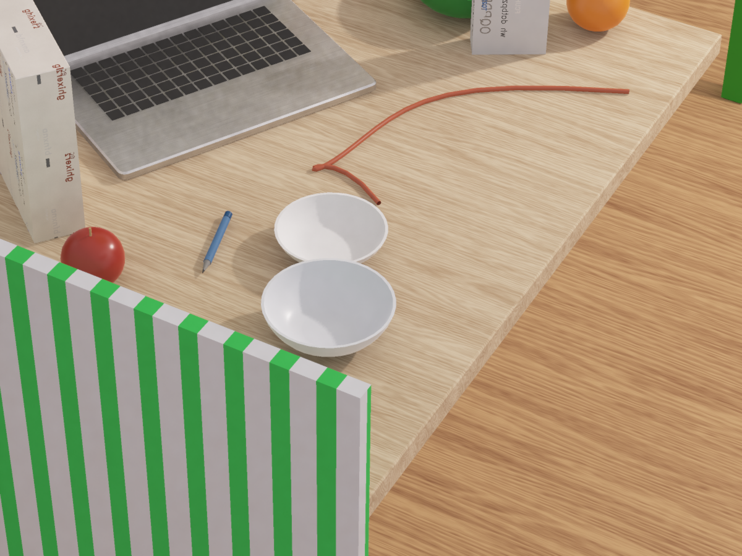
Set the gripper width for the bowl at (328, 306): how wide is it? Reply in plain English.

For the bowl at (328, 306), the width is 0.14 metres.

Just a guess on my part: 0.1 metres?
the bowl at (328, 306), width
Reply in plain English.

Edge to edge, the bowl at (328, 306) spans 0.14 metres.

